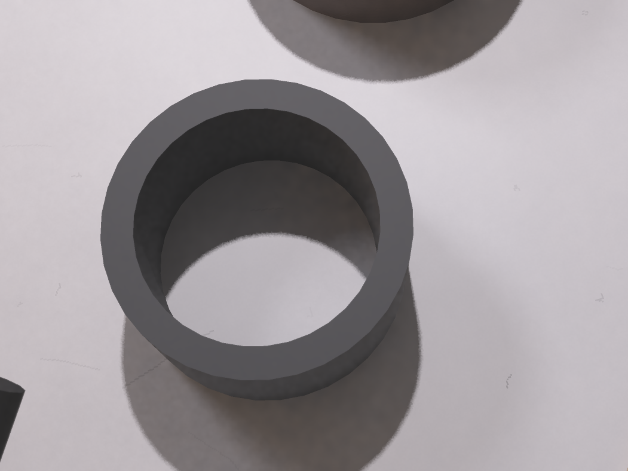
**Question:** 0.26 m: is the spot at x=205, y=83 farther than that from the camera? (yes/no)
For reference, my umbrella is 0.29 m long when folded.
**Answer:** yes

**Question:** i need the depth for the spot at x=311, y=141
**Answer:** about 0.35 m

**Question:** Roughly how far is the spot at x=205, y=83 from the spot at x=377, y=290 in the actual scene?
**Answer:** about 0.12 m

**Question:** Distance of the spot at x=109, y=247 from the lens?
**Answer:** about 0.33 m

